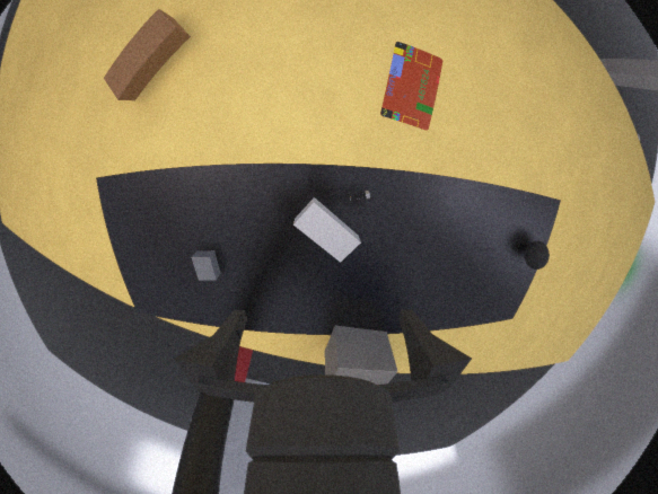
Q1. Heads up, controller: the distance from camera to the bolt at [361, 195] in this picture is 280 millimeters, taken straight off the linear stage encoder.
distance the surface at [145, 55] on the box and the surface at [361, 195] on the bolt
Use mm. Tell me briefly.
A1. 319 millimeters

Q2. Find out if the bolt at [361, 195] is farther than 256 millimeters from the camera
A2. Yes.

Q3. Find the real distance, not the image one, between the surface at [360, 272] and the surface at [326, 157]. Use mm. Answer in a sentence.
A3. I get 163 millimeters.

